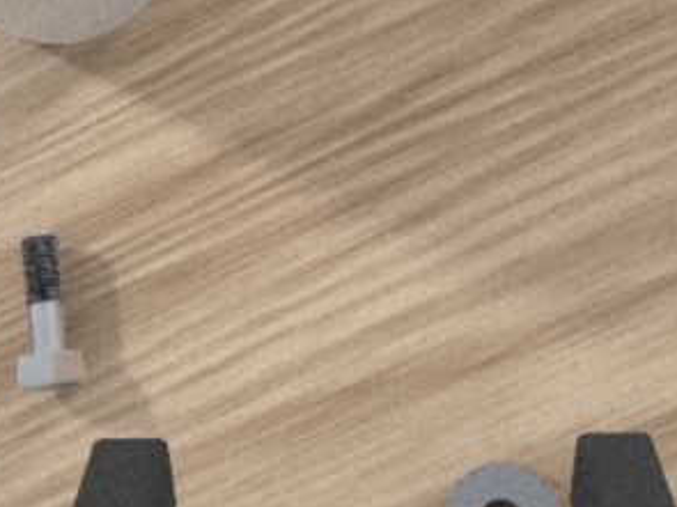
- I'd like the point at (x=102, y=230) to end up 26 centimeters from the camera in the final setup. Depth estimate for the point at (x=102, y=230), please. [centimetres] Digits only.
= 22.2
